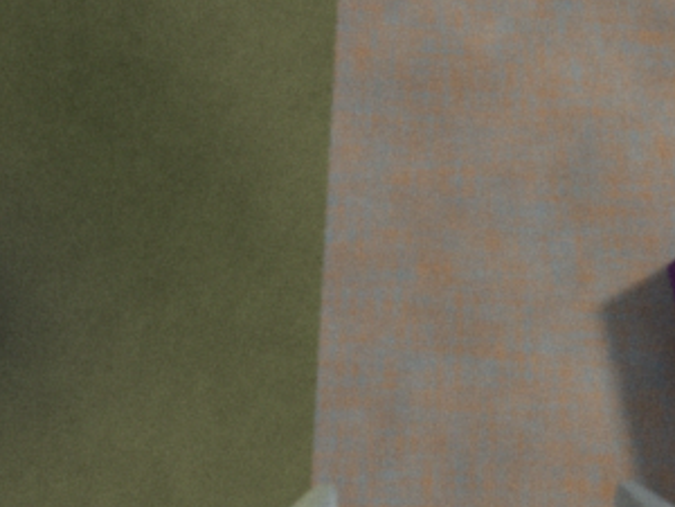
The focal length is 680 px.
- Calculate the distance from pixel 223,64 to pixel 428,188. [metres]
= 1.037
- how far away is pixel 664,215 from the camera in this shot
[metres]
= 0.282
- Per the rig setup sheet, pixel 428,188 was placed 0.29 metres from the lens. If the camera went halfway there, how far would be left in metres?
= 0.145
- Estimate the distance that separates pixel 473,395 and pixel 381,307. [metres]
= 0.05
